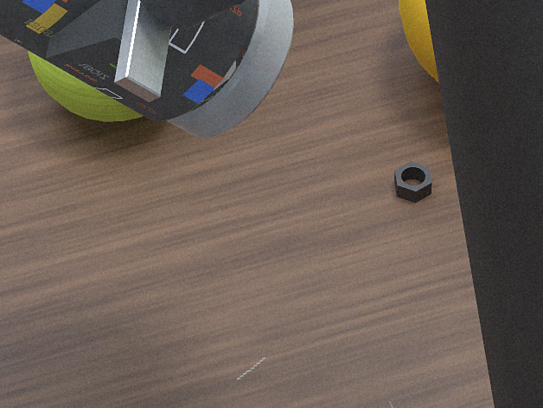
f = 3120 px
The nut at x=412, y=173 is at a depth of 115.3 cm.
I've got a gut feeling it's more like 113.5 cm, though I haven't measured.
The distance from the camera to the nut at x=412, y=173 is 115.3 cm.
